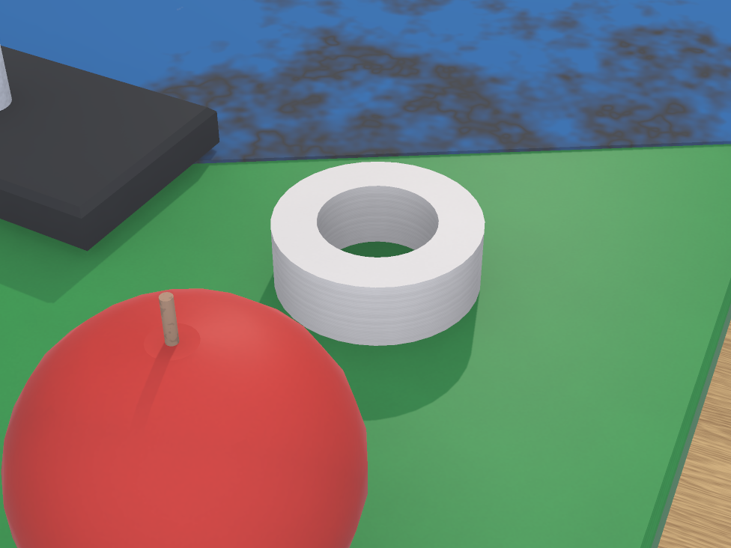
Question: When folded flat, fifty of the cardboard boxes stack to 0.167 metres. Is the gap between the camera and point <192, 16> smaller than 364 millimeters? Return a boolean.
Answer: false

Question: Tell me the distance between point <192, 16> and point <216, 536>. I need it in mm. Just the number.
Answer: 288

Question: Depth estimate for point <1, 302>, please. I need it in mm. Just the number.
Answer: 316

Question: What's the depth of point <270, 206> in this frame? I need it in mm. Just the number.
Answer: 350

